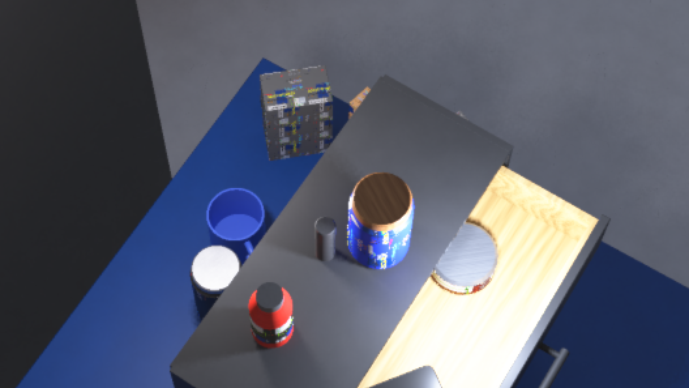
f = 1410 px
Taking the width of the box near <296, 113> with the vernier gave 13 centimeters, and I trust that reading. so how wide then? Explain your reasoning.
Real size = 13.0 cm, as given
Answer: 13.0 cm
